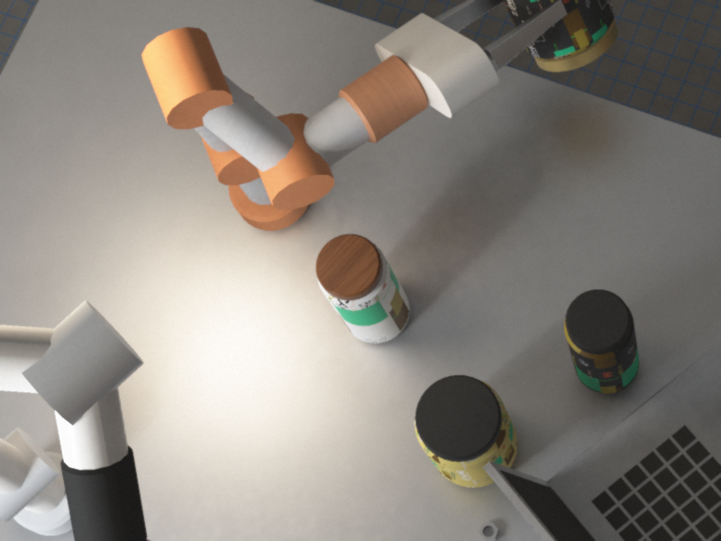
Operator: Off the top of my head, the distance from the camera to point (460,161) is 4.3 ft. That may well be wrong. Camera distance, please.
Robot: around 5.8 ft
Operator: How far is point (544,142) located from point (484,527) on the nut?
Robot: around 1.3 ft
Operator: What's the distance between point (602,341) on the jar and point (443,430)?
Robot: around 0.5 ft
